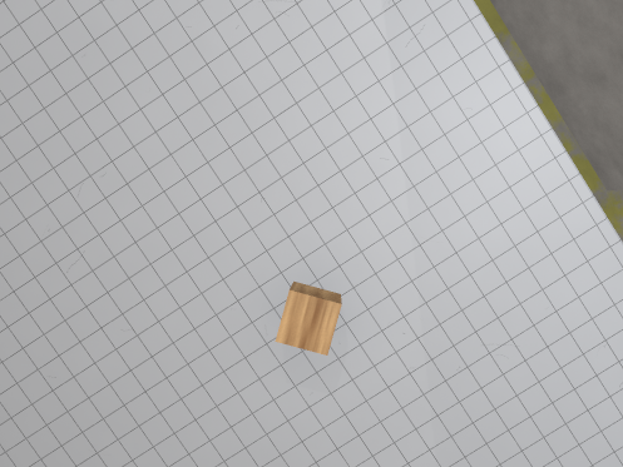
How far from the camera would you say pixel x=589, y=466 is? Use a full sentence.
Along the camera's viewing axis, pixel x=589, y=466 is 285 mm out.
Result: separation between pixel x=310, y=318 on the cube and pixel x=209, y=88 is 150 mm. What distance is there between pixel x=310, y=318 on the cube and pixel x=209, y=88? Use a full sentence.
Going straight from pixel x=310, y=318 on the cube to pixel x=209, y=88 covers 150 mm.
